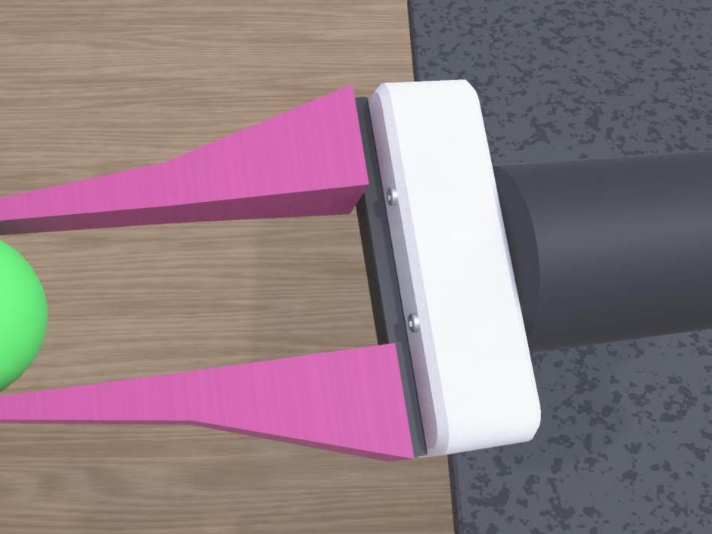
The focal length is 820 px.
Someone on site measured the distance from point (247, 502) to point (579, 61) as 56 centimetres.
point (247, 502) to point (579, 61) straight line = 56 centimetres.
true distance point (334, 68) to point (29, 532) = 78.2 centimetres.
